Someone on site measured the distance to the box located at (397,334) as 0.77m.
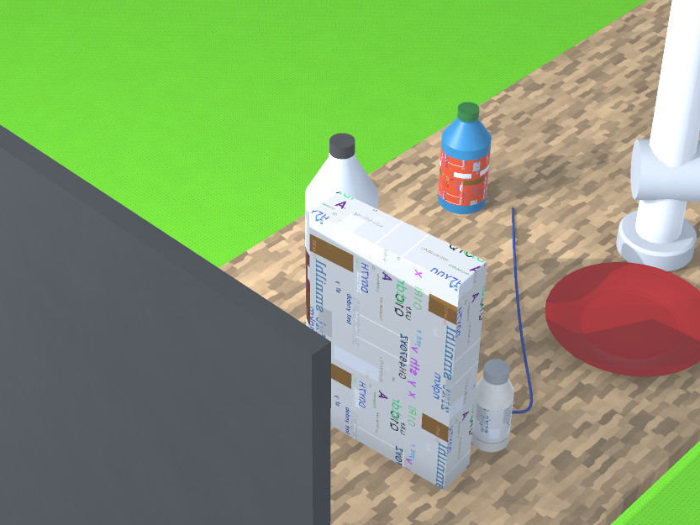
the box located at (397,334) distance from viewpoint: 0.77m
